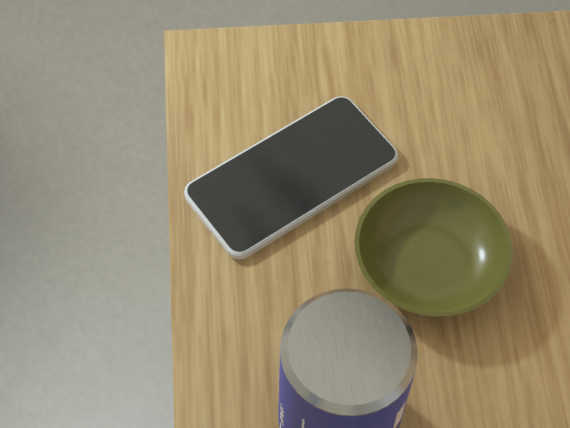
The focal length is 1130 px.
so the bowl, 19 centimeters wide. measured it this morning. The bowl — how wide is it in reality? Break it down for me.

Real size ≈ 19.0 cm, as given
There's nothing to calculate: the width is 19.0 cm.
